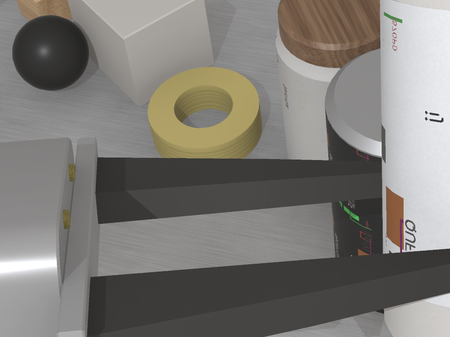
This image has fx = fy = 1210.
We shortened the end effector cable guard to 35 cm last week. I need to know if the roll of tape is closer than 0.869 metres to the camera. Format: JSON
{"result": true}
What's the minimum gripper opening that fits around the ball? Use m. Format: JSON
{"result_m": 0.042}
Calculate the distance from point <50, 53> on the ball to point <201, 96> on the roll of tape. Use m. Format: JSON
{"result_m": 0.086}
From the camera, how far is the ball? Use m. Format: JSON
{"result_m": 0.665}
